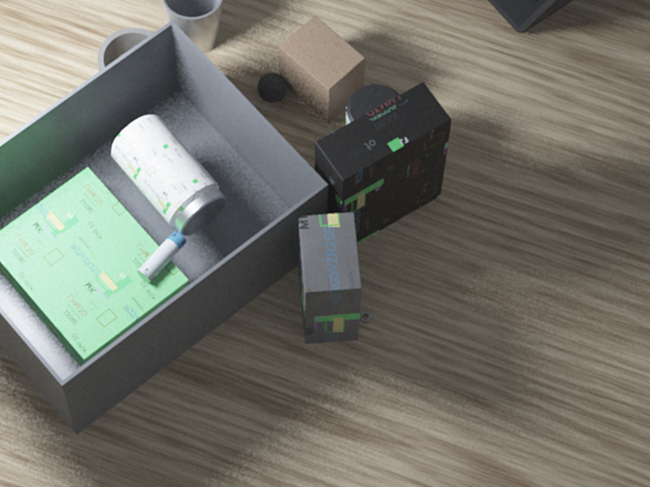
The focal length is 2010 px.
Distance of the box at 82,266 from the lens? Around 2.5 metres.
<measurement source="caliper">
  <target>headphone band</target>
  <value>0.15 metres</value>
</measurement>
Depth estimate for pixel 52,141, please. Roughly 2.5 metres from the viewpoint.
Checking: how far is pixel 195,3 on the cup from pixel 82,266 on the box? Roughly 0.4 metres in a straight line.
